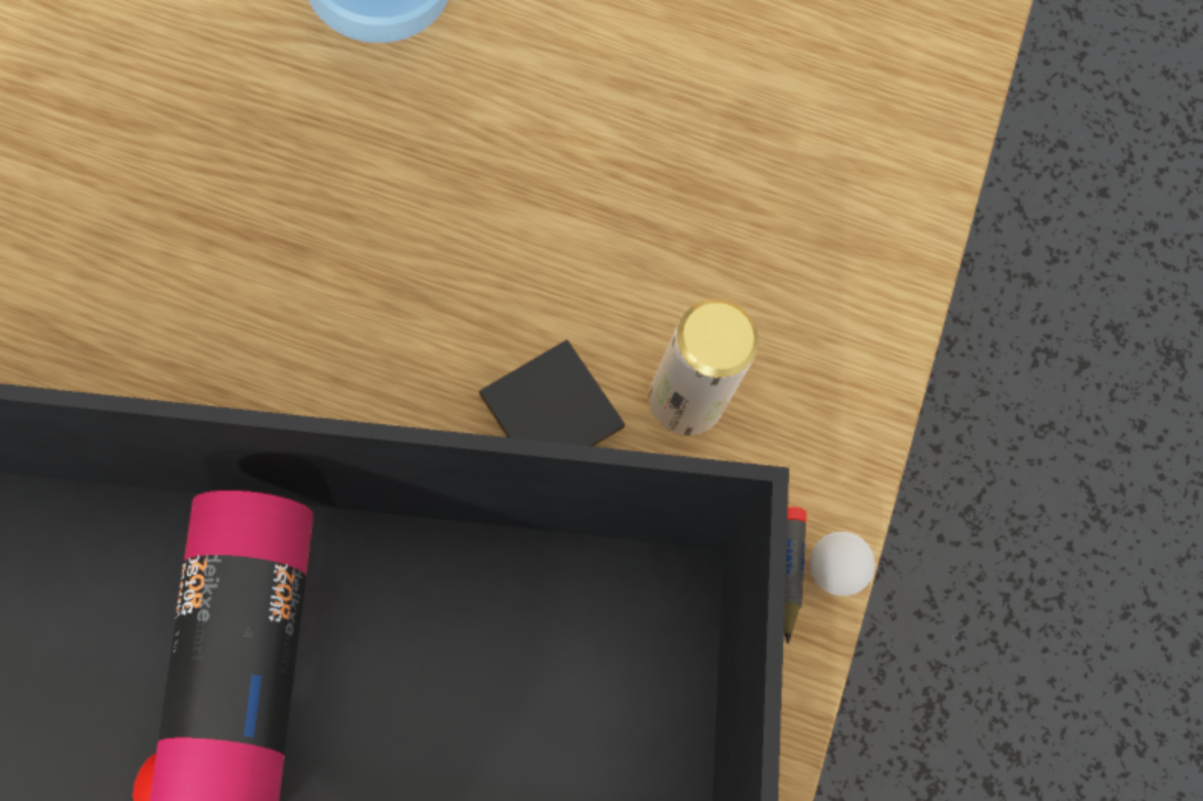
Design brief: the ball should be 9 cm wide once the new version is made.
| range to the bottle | 121 cm. |
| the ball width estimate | 4 cm. |
